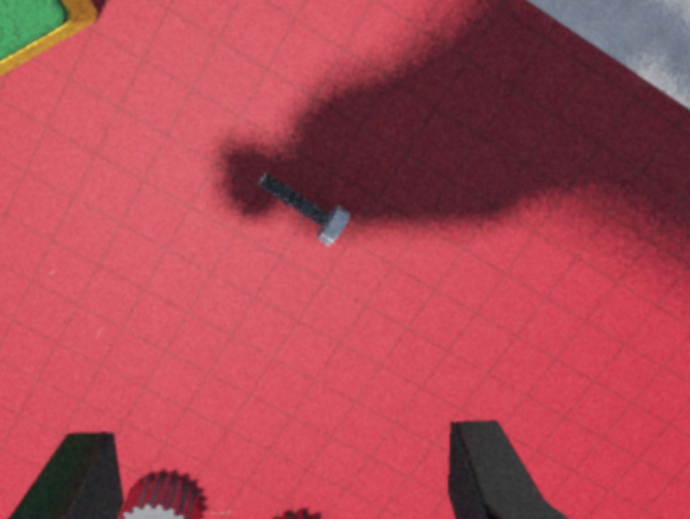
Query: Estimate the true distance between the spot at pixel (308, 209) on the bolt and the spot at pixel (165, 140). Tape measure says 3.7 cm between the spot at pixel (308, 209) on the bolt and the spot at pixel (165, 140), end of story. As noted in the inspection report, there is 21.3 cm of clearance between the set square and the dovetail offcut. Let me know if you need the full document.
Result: 3.7 cm.
